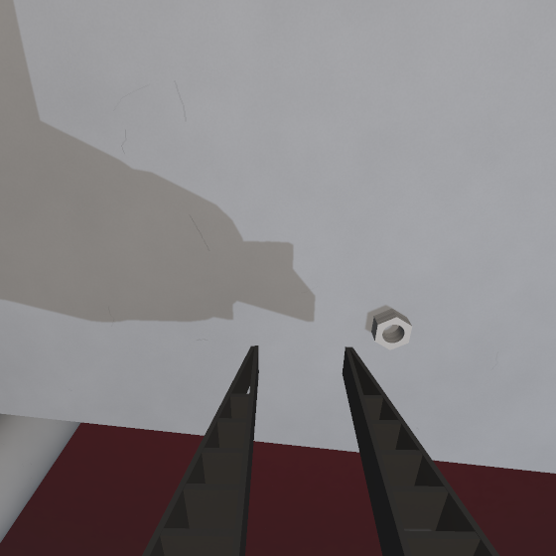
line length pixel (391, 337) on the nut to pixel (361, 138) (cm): 9
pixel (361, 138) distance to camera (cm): 14
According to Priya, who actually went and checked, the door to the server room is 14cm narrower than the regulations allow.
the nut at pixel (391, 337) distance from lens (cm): 18
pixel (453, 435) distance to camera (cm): 21
